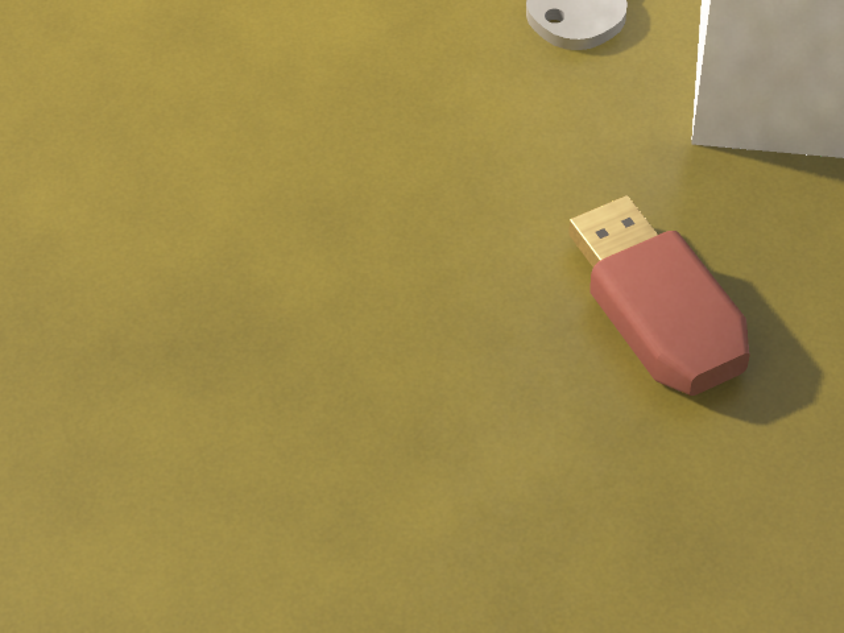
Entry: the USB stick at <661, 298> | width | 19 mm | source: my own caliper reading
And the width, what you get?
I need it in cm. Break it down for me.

True size ≈ 1.9 cm (from the question)
So the width is 1.9 cm.
